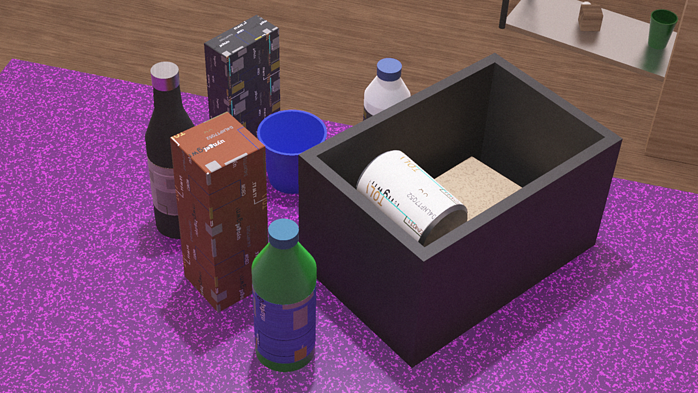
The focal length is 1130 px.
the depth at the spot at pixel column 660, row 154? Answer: Approximately 261 cm.
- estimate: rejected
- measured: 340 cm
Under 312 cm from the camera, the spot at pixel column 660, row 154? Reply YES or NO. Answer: NO.
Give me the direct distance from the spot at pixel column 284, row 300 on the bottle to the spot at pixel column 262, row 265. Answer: Approximately 5 cm.
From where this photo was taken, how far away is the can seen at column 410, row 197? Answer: Approximately 156 cm.
